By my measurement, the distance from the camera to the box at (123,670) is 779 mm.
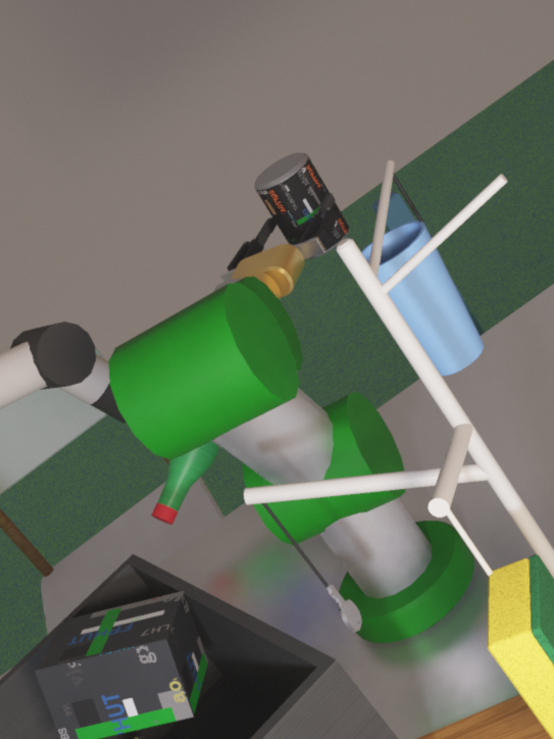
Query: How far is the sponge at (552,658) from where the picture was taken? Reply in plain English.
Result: The camera is 531 mm from the sponge at (552,658).
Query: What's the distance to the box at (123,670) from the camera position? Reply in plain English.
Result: According to the information above, 779 mm.
